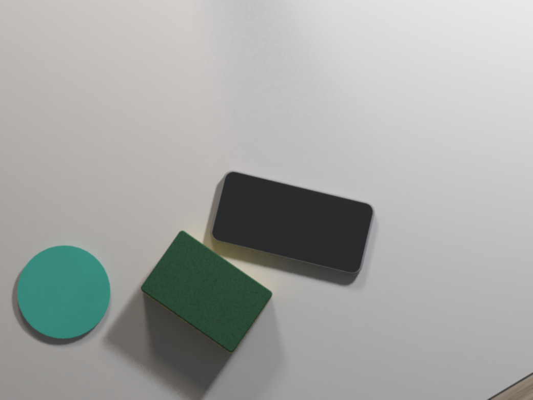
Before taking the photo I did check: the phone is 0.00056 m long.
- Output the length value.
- That 0.00056 m doesn't fit this picture. I'd estimate 0.15 m.
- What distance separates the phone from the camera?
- 1.63 m
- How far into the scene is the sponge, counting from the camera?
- 1.6 m
